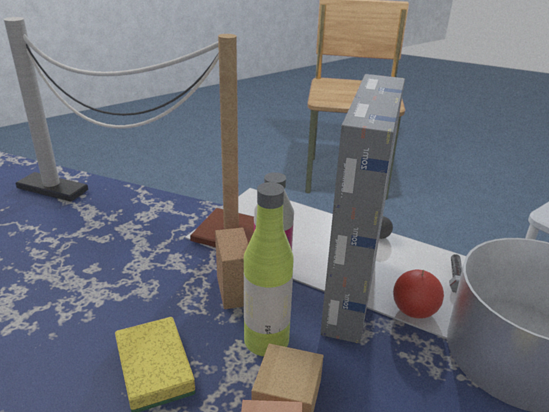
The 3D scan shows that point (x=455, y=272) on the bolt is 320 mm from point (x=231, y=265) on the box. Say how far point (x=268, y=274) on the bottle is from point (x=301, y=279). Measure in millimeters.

189 mm

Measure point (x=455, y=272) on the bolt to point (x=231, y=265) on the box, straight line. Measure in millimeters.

320 mm

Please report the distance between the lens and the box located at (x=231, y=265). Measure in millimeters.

628 mm

